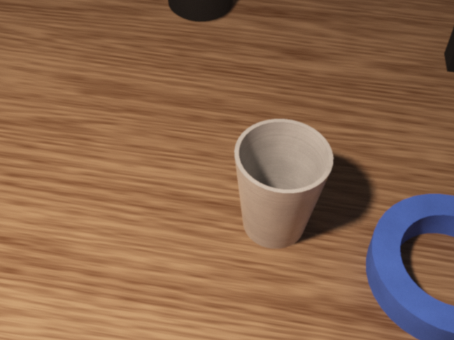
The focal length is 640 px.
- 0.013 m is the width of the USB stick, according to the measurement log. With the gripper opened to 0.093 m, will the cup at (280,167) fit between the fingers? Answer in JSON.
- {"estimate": true}
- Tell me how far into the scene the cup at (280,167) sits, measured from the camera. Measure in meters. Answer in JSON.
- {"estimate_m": 0.49}
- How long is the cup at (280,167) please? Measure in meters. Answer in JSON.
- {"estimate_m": 0.094}
